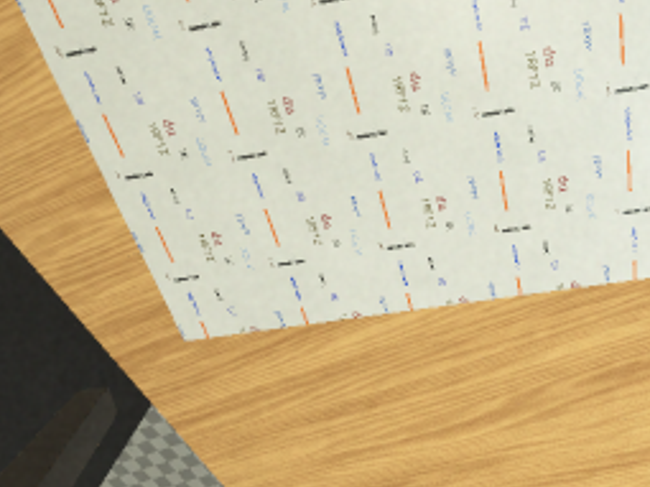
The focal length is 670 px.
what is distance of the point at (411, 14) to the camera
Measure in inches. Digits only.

10.5

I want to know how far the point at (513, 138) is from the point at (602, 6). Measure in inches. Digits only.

2.4

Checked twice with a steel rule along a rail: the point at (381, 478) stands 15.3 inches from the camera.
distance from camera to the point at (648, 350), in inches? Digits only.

12.2

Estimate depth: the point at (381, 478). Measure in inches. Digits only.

15.3

